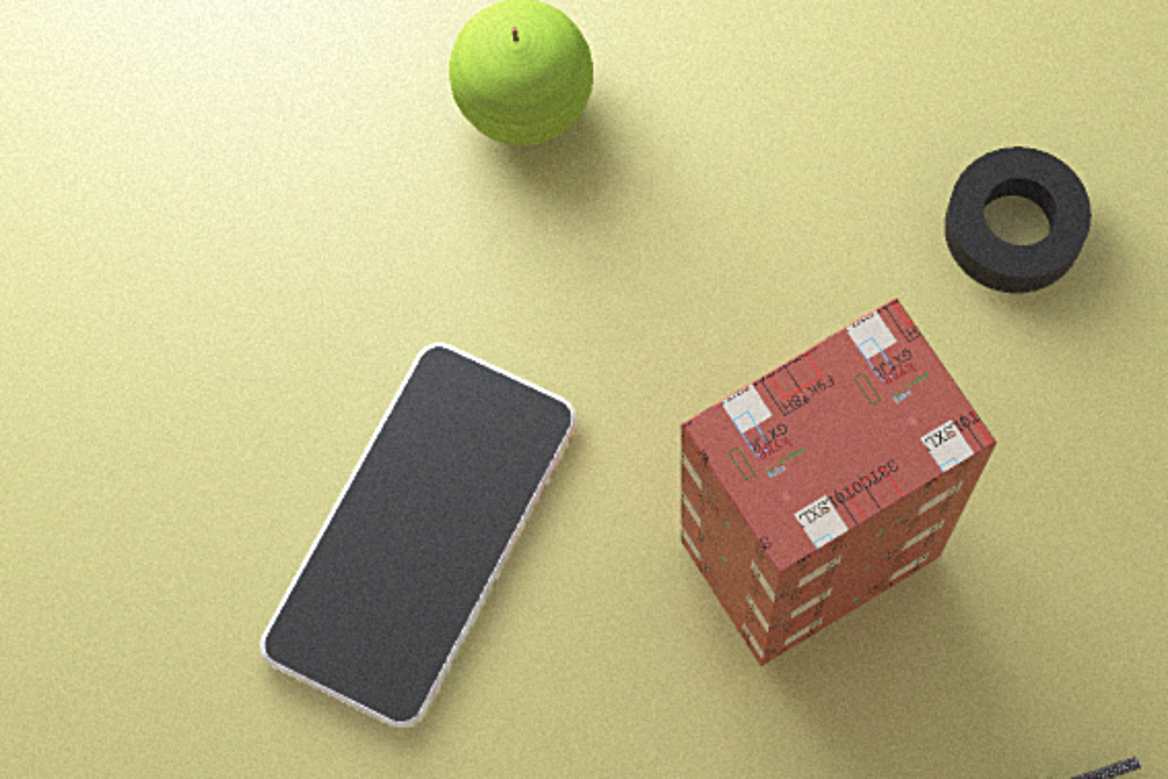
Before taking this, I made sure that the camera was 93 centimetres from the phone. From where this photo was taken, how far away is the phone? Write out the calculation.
Depth ≈ 93.0 cm (your figure)
So the depth is 93.0 cm.
